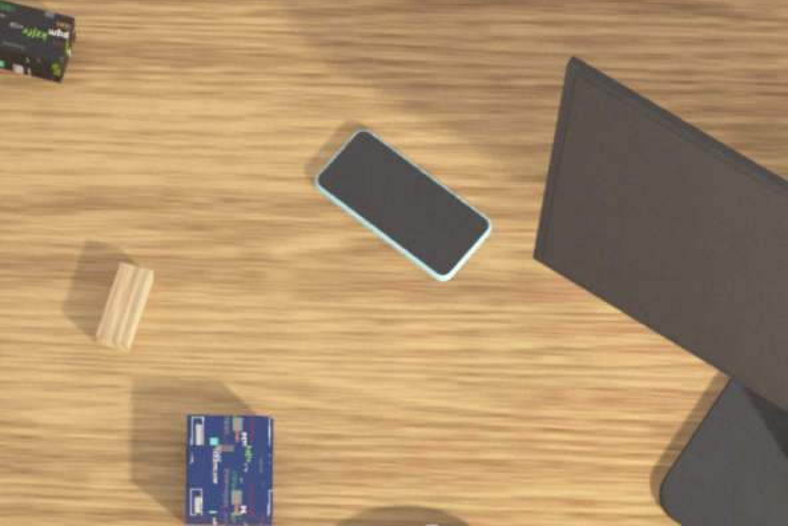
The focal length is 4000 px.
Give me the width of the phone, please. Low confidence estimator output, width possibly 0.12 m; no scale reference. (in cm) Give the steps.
Distance from the camera: about 335.3 cm
Edge pixels: (380, 235), (426, 173)
Apparent span = sqrt((426 - 380)^2 + (235 - 173)^2) = 77 px
True span = distance from the camera * apparent span / focal length = 335.3 * 77 / 4000 = 6.5 cm
